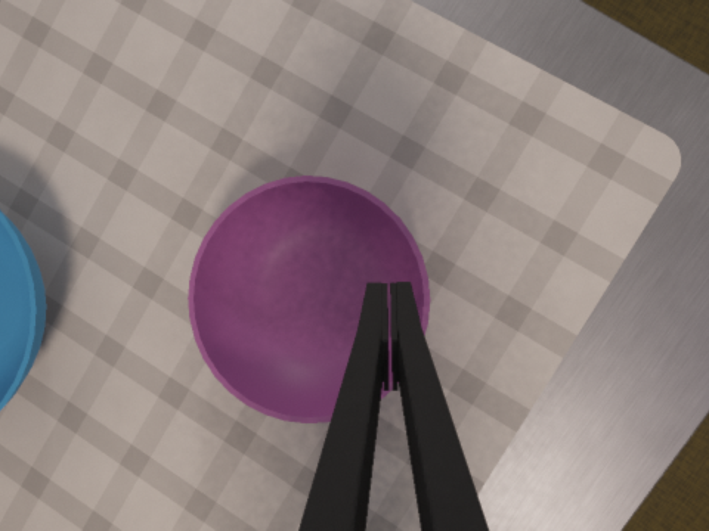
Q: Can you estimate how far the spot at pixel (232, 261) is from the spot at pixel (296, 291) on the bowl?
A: About 3.8 centimeters
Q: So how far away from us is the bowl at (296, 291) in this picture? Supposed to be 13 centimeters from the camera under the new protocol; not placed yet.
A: About 27.3 centimeters
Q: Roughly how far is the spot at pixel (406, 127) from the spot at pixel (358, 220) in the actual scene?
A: About 6.1 centimeters
